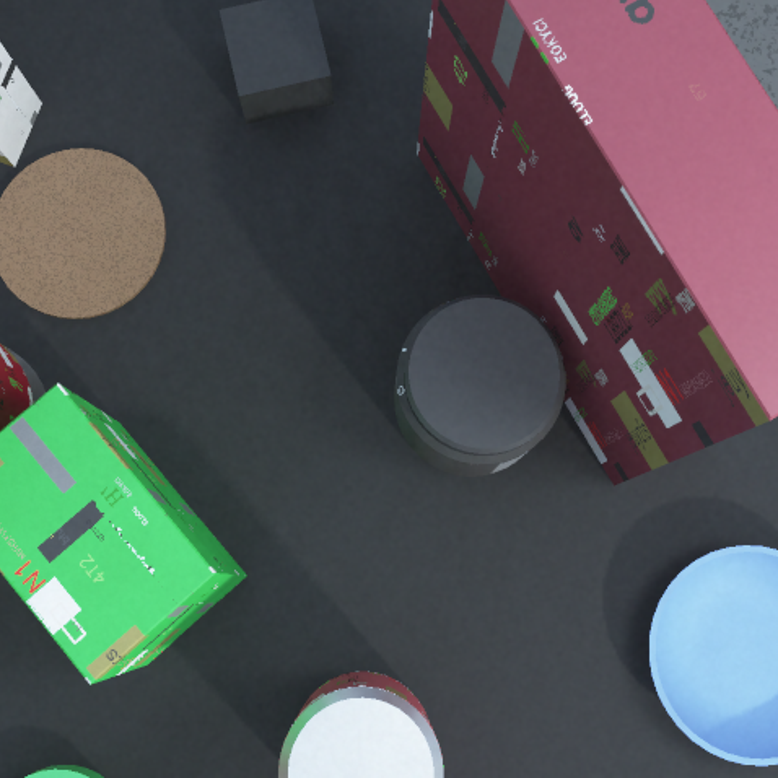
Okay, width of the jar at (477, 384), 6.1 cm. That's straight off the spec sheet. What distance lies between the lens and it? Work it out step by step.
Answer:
True span ≈ 6.1 cm, as given
Edges: (396, 385), (565, 385)
Apparent span = 565 - 396 = 169 px
Focal length ≈ 1520 px
Depth = focal length · true span / apparent span = 1520 · 6.1 / 169 = 54.9 cm
